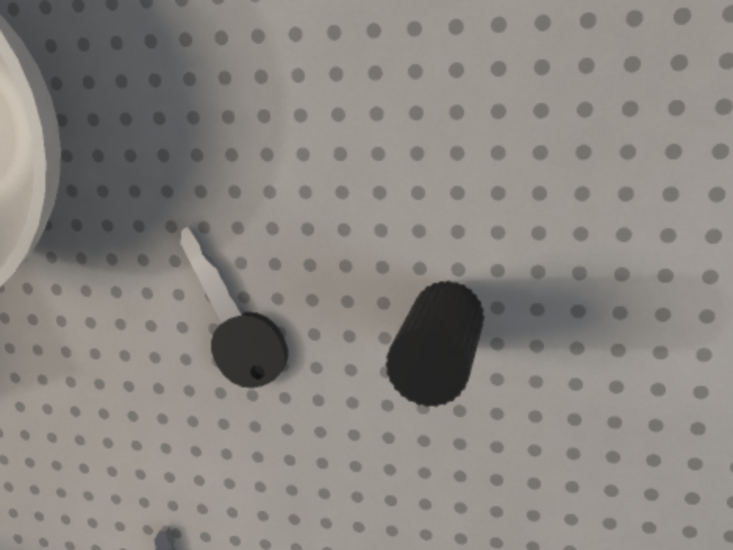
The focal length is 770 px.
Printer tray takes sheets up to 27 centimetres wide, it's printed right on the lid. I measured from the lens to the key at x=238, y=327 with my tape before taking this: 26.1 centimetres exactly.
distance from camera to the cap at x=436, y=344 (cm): 20.5
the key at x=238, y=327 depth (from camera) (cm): 26.1
